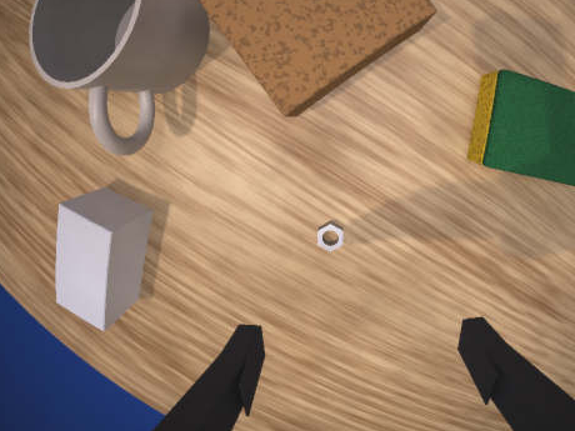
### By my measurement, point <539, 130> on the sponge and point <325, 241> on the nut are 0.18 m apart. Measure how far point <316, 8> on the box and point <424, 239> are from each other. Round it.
0.19 m

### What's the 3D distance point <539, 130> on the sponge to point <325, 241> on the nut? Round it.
0.18 m

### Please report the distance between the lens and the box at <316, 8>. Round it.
0.18 m

